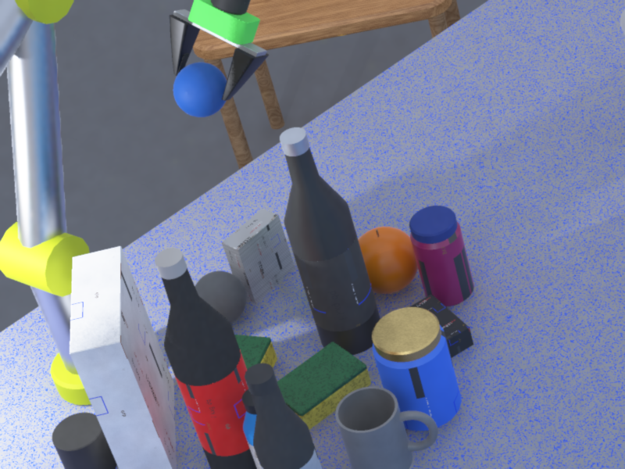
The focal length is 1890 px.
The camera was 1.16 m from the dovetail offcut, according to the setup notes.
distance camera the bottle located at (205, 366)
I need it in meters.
2 m
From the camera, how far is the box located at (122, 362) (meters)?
2.02 m
